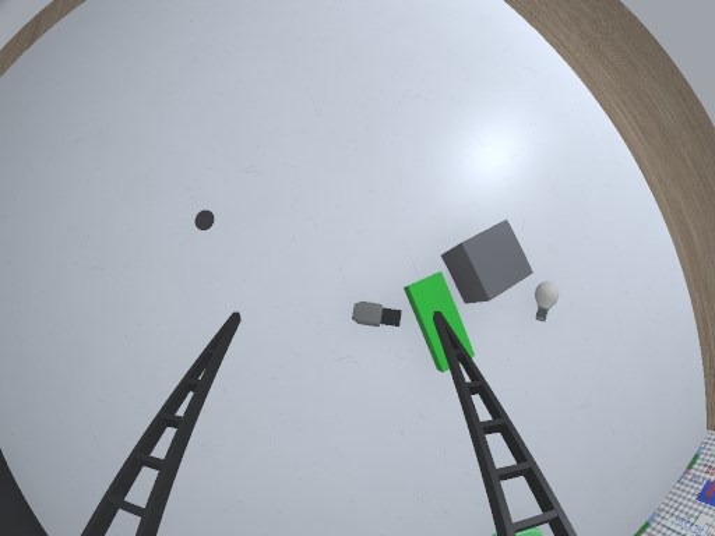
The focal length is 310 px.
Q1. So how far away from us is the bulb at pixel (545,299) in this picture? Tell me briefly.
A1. The camera is 260 millimetres from the bulb at pixel (545,299).

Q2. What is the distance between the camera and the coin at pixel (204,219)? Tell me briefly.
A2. I'd estimate 270 millimetres.

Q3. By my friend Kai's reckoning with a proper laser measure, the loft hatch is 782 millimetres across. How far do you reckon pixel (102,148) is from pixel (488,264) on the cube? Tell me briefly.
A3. My estimate is 456 millimetres.

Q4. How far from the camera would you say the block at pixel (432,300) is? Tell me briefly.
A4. It's roughly 256 millimetres from the lens.

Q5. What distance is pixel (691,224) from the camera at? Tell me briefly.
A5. 1160 millimetres or so.

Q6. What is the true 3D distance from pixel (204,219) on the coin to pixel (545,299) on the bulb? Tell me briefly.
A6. Approximately 339 millimetres.

